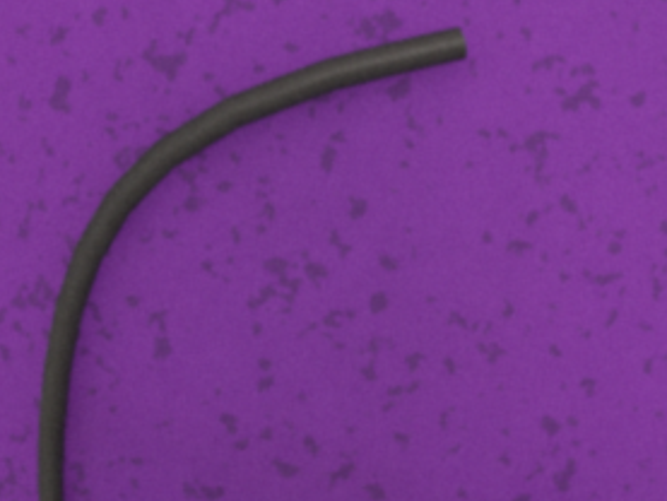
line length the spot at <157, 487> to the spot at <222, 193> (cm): 7
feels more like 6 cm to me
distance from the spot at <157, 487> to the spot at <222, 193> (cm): 7
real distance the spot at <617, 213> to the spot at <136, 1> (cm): 11
